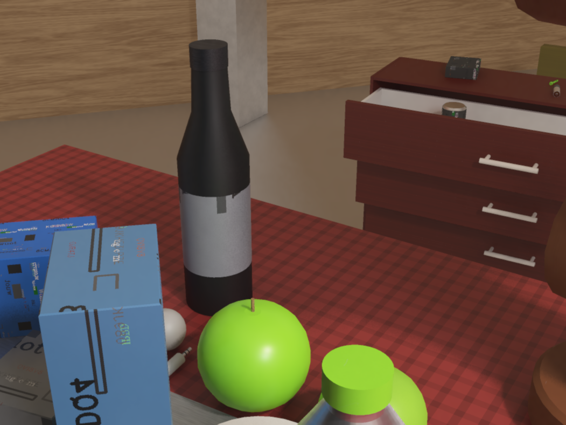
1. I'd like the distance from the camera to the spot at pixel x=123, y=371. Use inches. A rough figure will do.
17 inches.
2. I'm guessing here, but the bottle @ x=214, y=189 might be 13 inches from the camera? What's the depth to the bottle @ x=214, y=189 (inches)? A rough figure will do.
25 inches.
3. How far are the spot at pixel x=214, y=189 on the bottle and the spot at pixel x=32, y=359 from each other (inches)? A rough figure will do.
7 inches.
